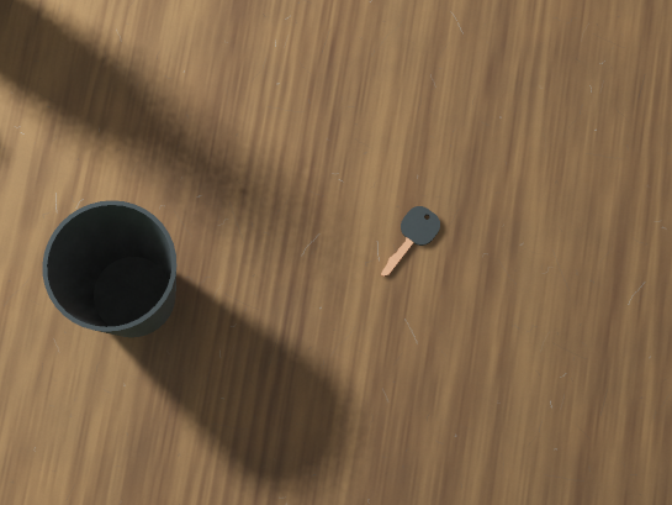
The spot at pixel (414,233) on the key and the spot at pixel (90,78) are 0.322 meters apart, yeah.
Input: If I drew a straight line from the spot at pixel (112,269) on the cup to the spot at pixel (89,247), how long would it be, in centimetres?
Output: 5.3
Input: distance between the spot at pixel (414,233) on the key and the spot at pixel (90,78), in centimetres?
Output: 32.2
